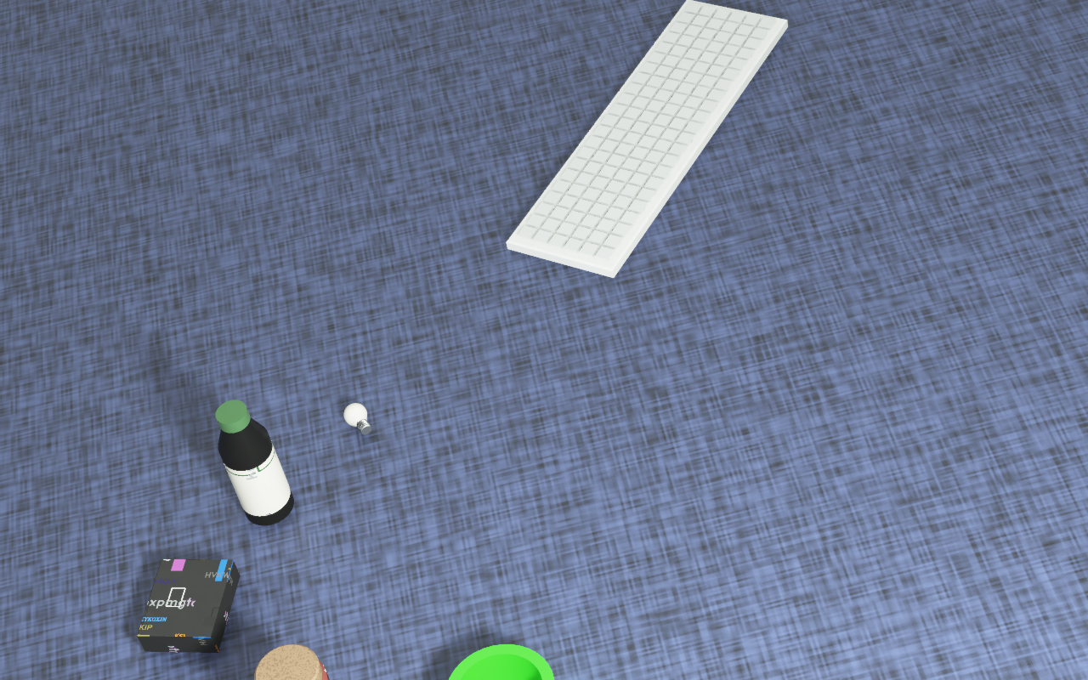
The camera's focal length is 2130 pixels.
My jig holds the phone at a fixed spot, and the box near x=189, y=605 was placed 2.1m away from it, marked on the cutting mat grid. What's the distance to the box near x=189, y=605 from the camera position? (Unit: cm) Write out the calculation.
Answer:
Distance from the camera = 210.0 cm (as stated)
Answer: 210.0 cm
